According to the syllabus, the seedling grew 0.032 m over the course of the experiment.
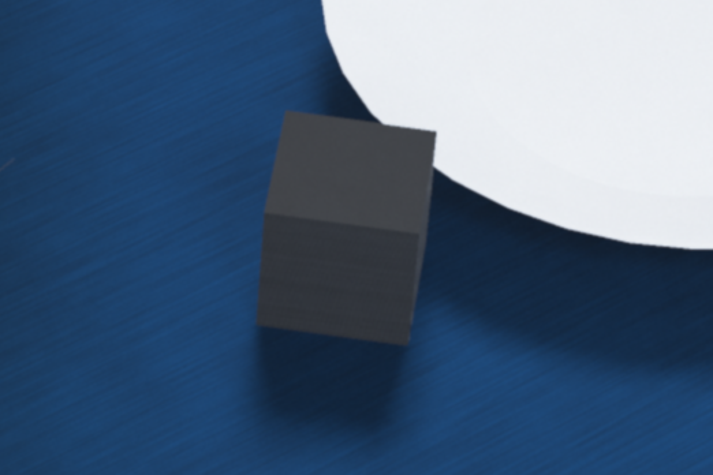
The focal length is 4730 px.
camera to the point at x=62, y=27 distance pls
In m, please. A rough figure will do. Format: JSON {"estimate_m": 1.3}
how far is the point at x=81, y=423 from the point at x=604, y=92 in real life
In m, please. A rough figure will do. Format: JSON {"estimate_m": 0.2}
